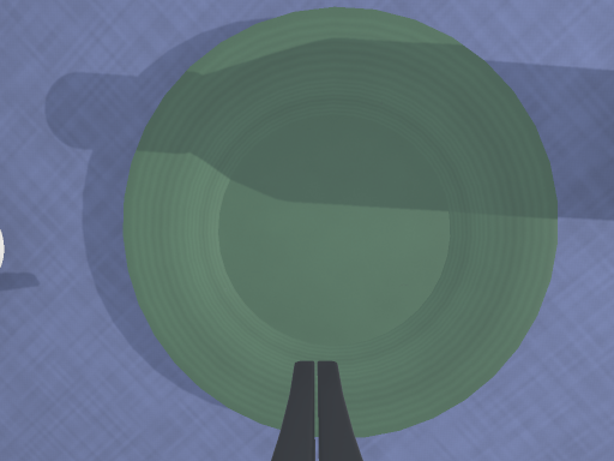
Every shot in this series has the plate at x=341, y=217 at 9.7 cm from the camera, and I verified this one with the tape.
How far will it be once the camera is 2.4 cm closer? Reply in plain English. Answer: That would be 7.3 cm.
